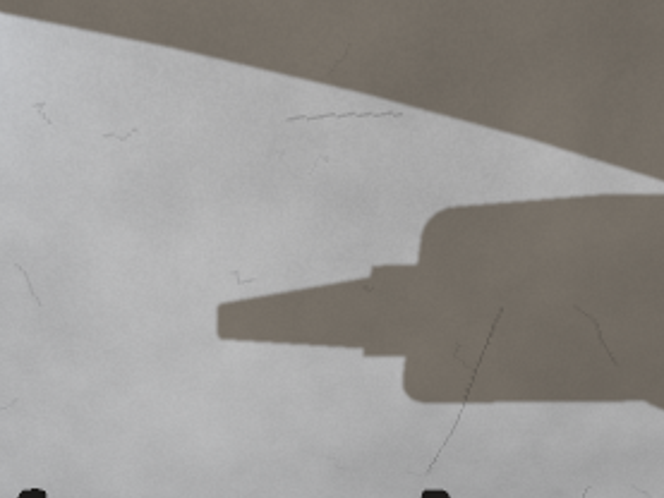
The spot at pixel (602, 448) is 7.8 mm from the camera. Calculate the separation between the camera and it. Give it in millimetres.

About 217 mm, going by the photo. Is 7.8 mm a typo?

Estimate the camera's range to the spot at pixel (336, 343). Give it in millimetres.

Roughly 192 mm

